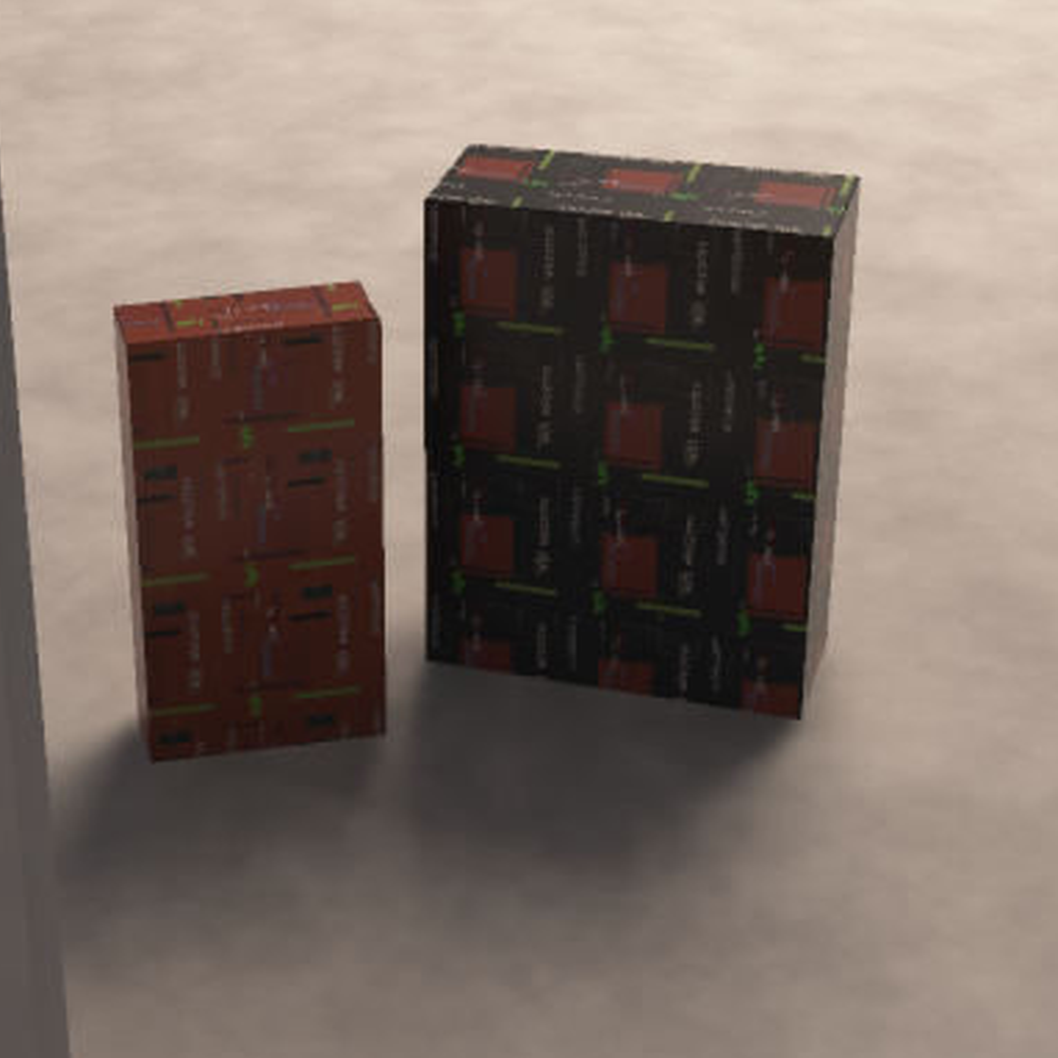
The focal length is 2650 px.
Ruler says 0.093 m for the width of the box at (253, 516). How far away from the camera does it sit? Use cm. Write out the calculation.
Real span ≈ 9.3 cm, as given
Edges: (129, 528), (383, 513)
Span in pixels = √((383 - 129)² + (528 - 513)²) = 254 px
Distance = focal length × real span / span in pixels = 2650 × 9.3 / 254 = 97.0 cm
